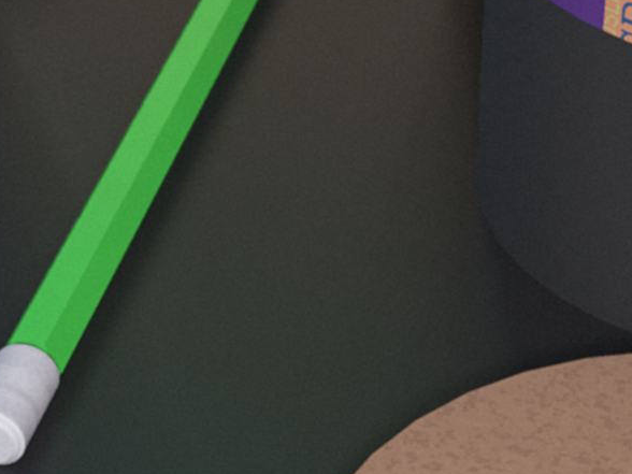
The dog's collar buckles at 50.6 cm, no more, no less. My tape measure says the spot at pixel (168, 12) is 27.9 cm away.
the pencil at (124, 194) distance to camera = 23.9 cm
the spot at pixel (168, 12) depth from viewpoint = 27.9 cm
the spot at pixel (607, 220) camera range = 22.5 cm
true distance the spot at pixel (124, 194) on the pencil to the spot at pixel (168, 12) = 4.6 cm
